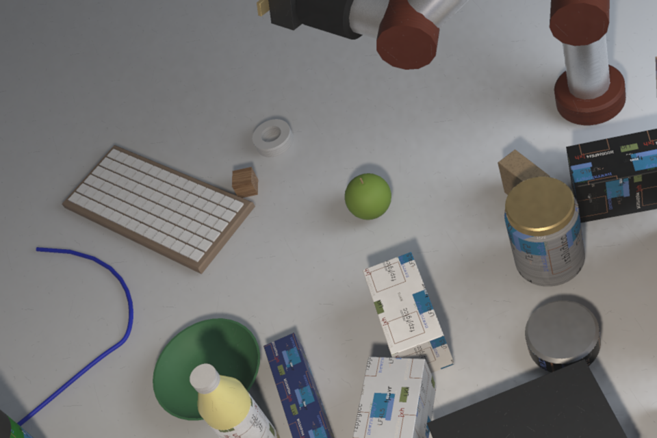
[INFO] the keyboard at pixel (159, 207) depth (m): 1.484
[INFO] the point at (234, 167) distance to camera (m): 1.516
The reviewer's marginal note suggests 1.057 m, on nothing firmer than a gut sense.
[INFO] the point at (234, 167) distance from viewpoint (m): 1.516
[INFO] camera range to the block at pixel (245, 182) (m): 1.448
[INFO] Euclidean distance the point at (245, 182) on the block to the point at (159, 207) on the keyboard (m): 0.141
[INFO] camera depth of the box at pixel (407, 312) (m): 1.186
